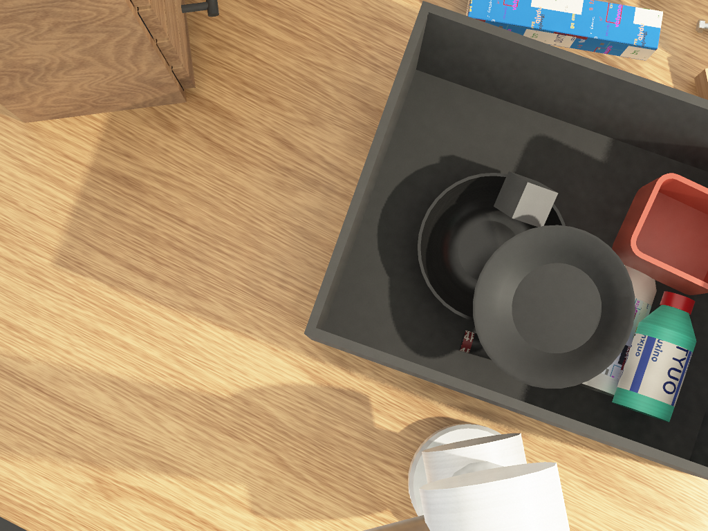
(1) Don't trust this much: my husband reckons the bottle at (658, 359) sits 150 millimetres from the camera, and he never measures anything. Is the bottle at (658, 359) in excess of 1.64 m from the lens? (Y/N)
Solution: N
